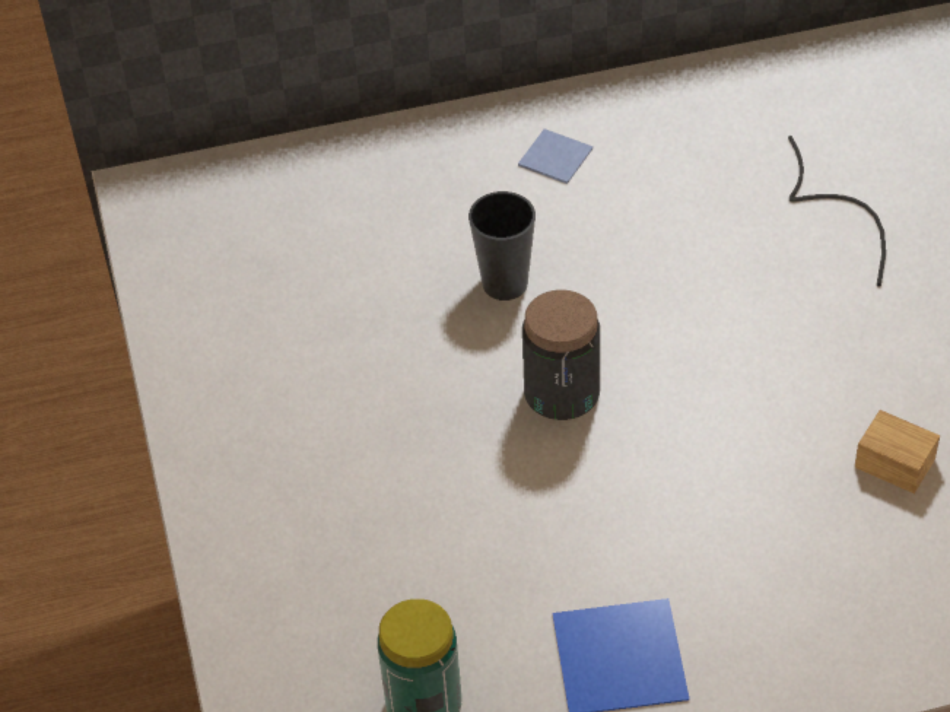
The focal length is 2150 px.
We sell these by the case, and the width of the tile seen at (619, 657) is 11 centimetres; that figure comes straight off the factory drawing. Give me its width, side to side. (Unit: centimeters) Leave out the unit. 11
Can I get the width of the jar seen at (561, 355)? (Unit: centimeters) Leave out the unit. 8
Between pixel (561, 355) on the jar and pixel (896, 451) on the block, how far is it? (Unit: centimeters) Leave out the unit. 34
